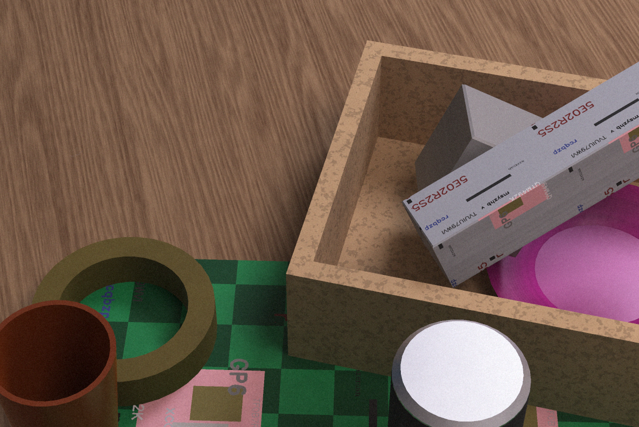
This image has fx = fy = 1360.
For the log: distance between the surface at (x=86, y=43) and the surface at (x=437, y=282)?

They're about 33.2 cm apart.

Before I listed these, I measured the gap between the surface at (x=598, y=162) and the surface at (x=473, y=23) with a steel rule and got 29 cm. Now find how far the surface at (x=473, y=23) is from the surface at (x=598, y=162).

I get 29 cm.

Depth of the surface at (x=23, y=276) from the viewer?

Depth: 84.4 cm.

